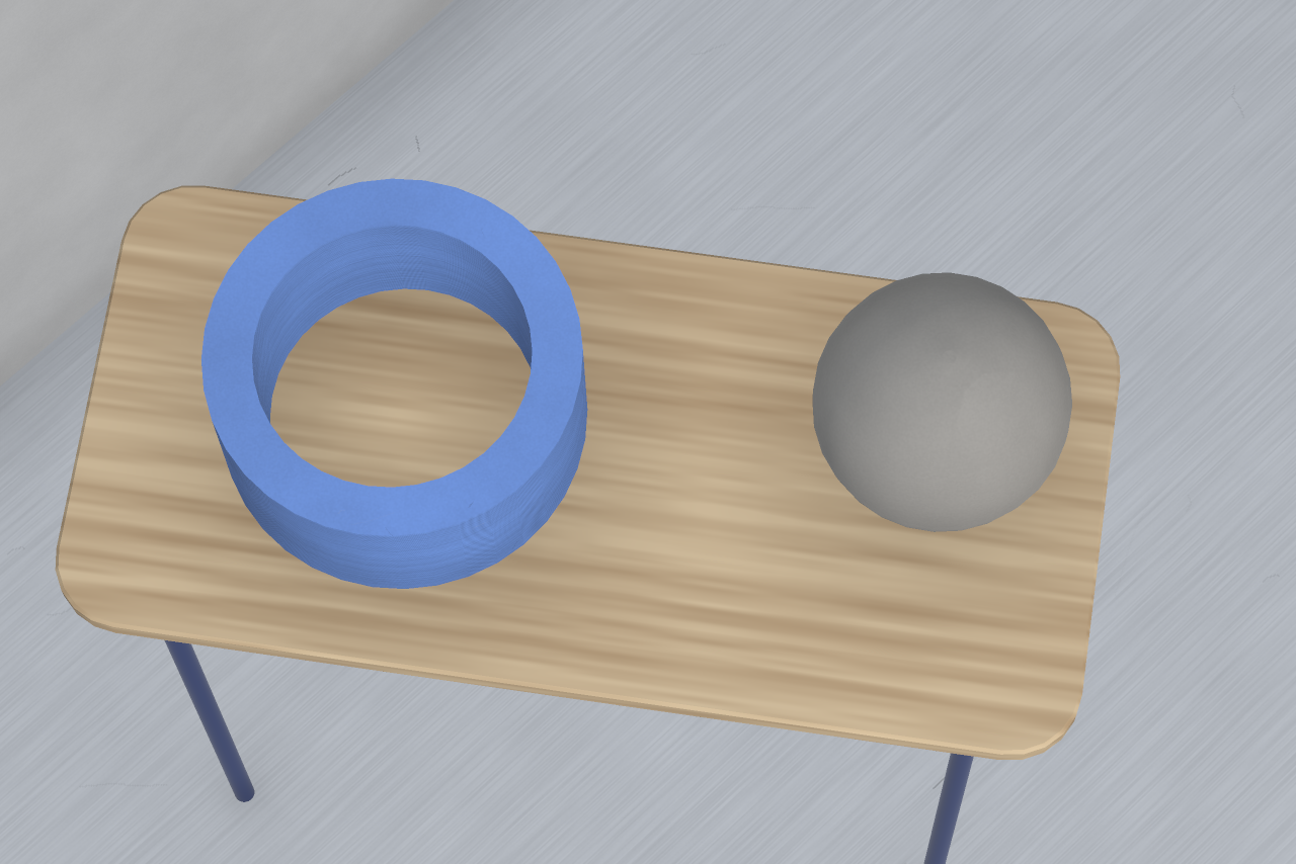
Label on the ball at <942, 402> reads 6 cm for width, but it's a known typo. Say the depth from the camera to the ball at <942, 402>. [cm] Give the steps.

Actual size ≈ 6.9 cm
Opposite edges: (826, 459), (1057, 344)
Size in the image = √((1057 - 826)² + (459 - 344)²) = 258 px
Focal length ≈ 3910 px
Depth = focal length × actual size / size in the image = 3910 × 6.9 / 258 = 104.6 cm
